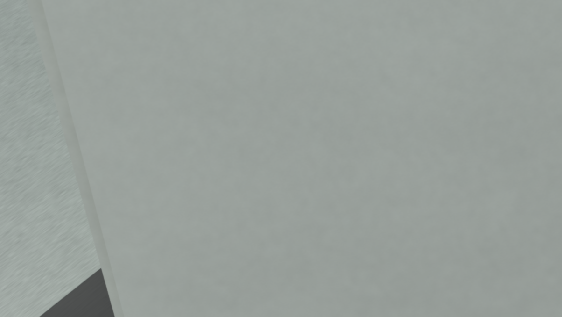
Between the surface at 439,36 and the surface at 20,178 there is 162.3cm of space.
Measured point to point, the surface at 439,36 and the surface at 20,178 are 162.3cm apart.
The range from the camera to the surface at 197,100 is 22.4cm.
